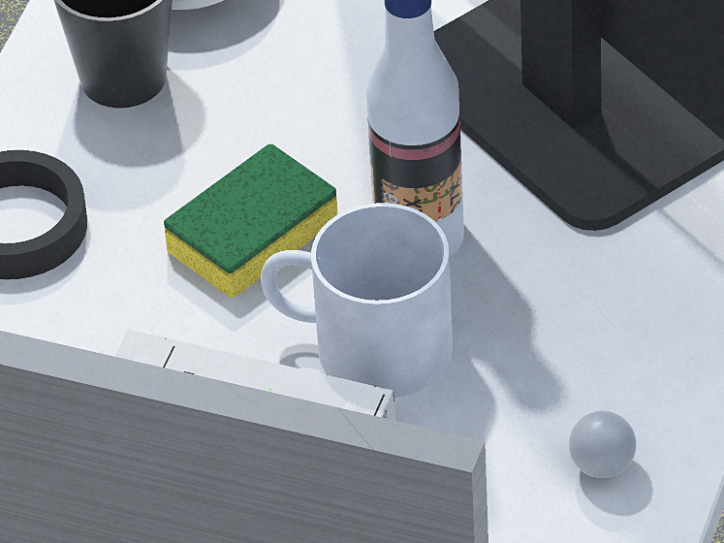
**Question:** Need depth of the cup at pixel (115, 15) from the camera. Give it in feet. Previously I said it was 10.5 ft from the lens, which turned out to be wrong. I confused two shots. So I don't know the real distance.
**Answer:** 9.9 ft.

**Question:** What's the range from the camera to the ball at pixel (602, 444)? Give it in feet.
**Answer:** 9 ft.

